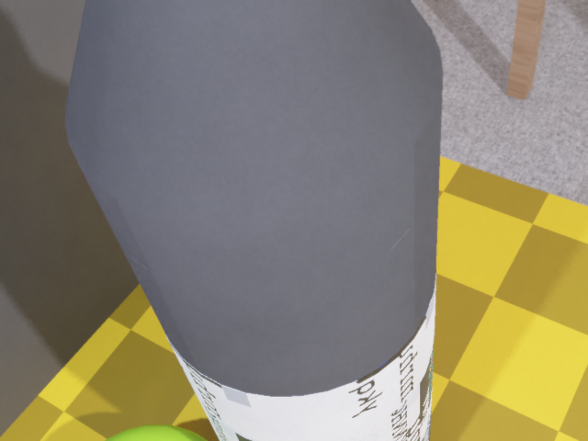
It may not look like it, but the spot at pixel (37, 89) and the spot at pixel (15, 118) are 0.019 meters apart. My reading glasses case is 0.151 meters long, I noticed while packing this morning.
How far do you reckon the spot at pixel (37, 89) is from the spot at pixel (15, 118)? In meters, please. 0.019 meters
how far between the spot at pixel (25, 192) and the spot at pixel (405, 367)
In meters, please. roughly 0.239 meters
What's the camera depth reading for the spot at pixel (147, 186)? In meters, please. roughly 0.183 meters
